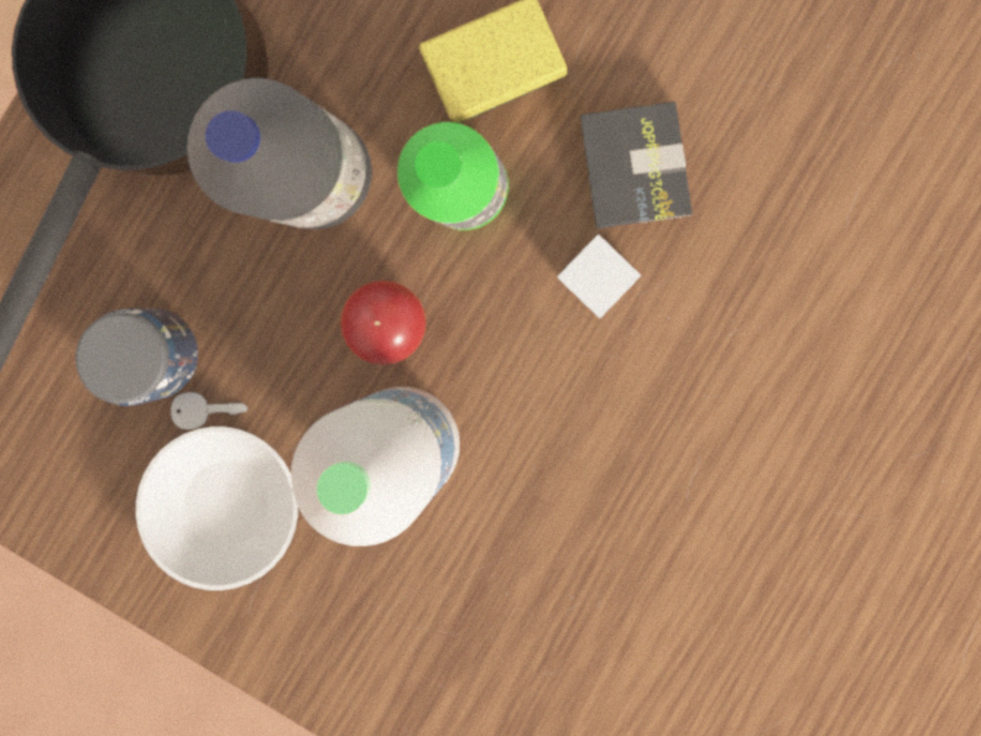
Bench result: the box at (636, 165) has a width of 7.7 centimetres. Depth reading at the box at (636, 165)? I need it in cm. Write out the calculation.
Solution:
Real size ≈ 7.7 cm (from the question)
Edge pixels: (588, 172), (683, 158)
Apparent size = √((683 - 588)² + (172 - 158)²) = 96 px
Focal length ≈ 1750 px
Distance = focal length · real size / apparent size = 1750 · 7.7 / 96 = 140.4 cm
